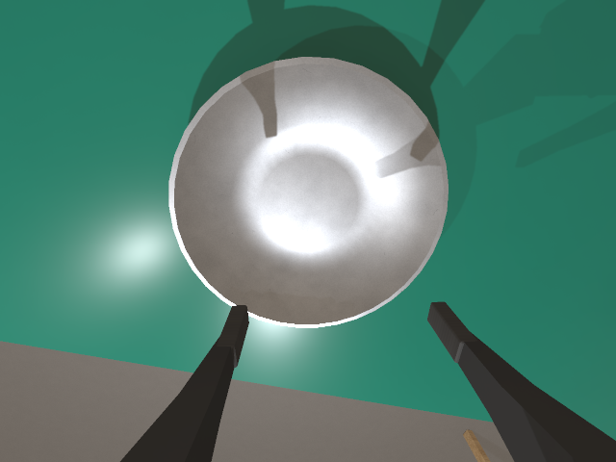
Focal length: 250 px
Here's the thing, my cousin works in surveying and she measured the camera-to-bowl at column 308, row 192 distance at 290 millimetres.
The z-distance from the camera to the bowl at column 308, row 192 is 290 millimetres.
